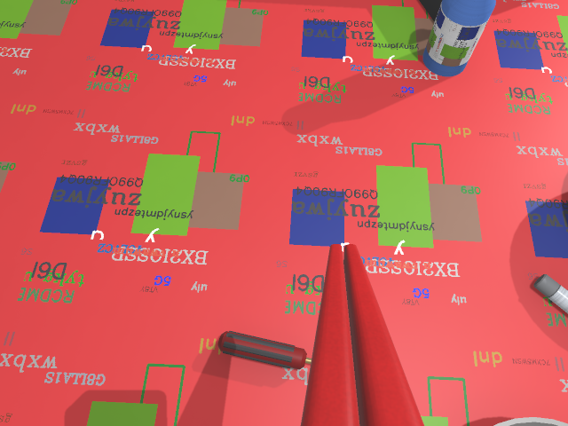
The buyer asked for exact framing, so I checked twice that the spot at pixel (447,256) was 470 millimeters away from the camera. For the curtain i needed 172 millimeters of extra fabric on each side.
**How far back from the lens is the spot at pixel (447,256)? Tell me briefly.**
470 millimeters.

